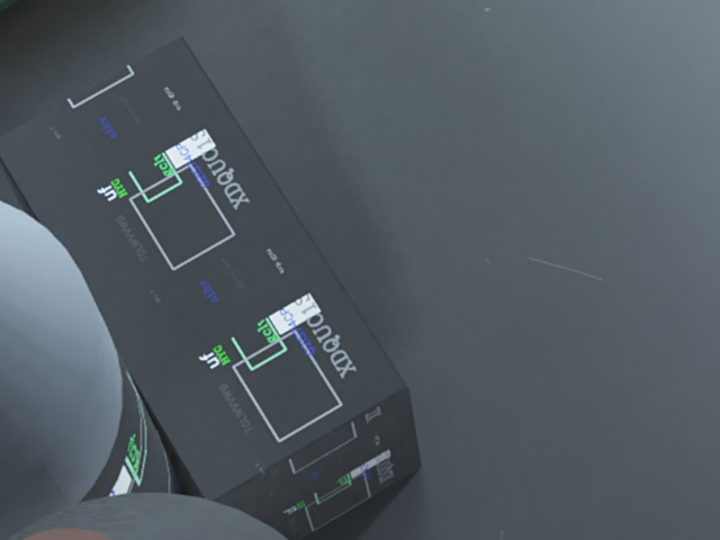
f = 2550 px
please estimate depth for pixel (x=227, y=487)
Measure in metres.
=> 0.658
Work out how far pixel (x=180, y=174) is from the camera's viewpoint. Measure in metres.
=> 0.691
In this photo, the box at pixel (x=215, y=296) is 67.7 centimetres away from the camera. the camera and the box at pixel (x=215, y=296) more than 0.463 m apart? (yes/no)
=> yes
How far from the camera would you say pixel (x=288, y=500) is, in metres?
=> 0.688
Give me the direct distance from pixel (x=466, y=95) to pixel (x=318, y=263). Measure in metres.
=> 0.115
